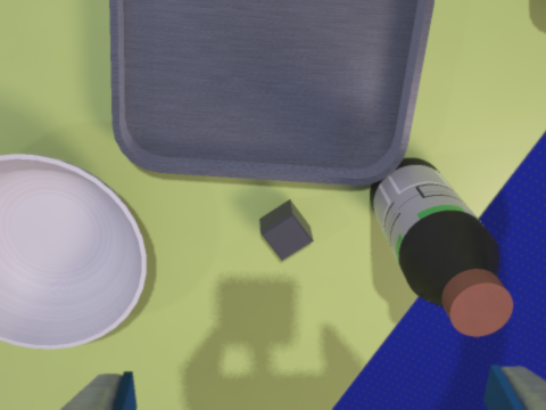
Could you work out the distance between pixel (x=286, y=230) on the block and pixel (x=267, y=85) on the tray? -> Around 94 millimetres.
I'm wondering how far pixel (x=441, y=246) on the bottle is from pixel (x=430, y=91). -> I'd say 125 millimetres.
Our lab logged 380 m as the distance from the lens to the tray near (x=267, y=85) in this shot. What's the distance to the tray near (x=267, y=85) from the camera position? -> About 380 millimetres, going by the photo. Is 380 m a typo?
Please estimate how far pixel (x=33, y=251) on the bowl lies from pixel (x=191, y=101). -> Roughly 155 millimetres in a straight line.
